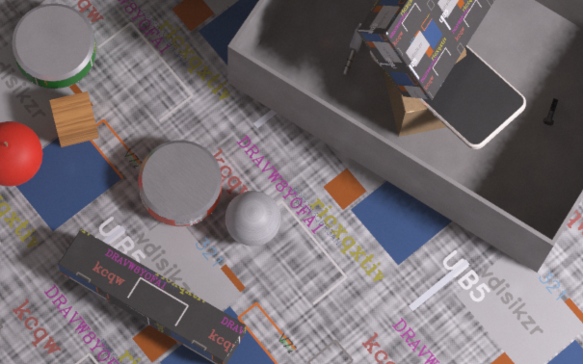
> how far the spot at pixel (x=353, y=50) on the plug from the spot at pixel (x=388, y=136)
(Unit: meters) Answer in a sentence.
A string stretched from the spot at pixel (x=353, y=50) on the plug to the spot at pixel (x=388, y=136) would measure 0.1 m.
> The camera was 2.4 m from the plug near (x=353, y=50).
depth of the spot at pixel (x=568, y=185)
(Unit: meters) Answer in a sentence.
The z-distance from the camera to the spot at pixel (x=568, y=185) is 2.38 m.
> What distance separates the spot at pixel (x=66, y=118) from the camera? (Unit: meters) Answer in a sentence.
The range from the camera to the spot at pixel (x=66, y=118) is 2.34 m.
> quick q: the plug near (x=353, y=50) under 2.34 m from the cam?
Nope.
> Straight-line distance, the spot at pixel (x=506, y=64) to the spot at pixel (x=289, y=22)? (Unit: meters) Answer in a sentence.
A straight line from the spot at pixel (x=506, y=64) to the spot at pixel (x=289, y=22) would be 0.24 m long.
